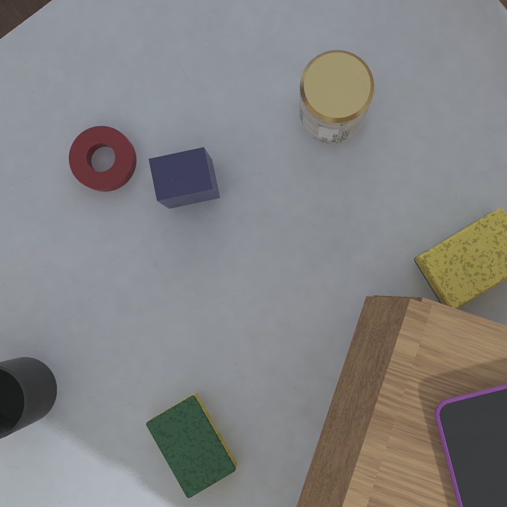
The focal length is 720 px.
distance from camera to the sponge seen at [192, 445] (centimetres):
77.3
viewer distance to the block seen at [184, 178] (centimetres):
74.7
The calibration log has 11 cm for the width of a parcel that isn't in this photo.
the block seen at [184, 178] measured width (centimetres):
6.4
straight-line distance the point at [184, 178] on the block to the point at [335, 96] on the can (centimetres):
17.6
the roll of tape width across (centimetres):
7.5
